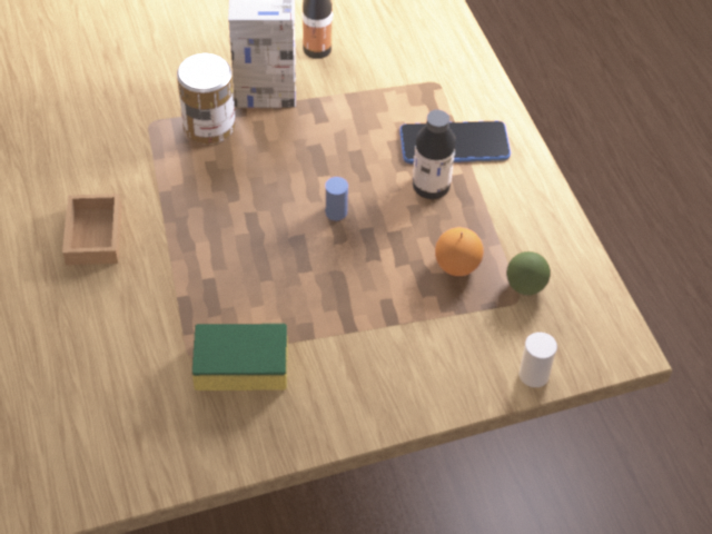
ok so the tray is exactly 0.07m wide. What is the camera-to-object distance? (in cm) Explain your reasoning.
Physical size ≈ 7.0 cm (given)
Endpoints: (65, 227), (119, 230)
Size in pixels = √((119 − 65)² + (230 − 227)²) = 54 px
Focal length ≈ 1290 px
Depth = focal length × physical size / size in pixels = 1290 × 7.0 / 54 = 167.2 cm
